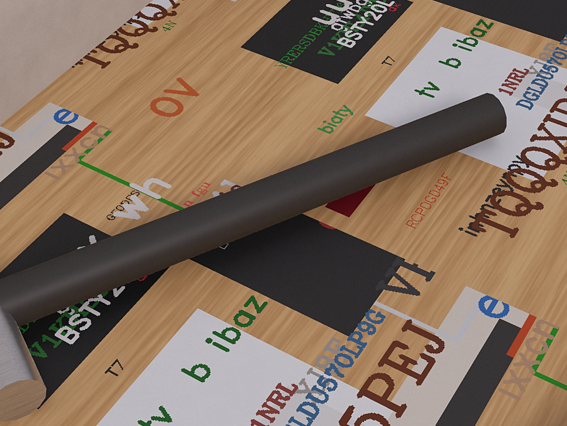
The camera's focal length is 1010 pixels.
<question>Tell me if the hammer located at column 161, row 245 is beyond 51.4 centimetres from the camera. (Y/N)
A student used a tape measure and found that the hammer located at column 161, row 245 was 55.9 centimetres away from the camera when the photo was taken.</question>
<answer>Y</answer>
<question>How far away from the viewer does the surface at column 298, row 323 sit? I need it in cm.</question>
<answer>55.2</answer>
